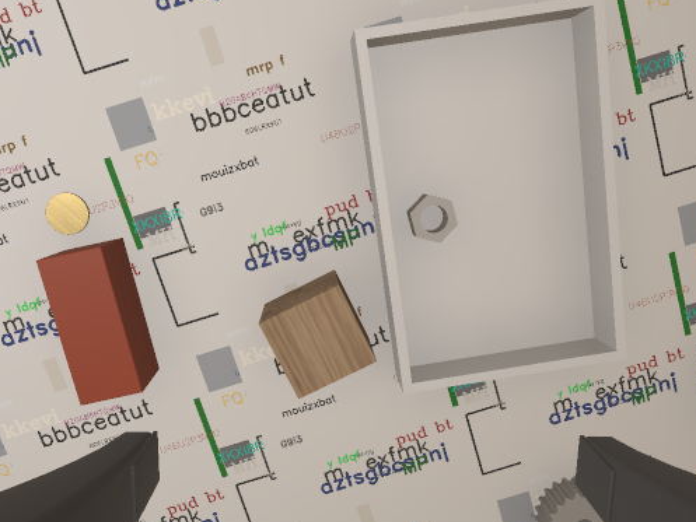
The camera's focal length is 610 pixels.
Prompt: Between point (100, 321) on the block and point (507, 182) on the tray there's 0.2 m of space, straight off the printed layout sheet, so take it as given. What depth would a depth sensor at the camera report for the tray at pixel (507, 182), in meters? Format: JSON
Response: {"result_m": 0.299}

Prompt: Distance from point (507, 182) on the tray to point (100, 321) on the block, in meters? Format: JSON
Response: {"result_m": 0.2}

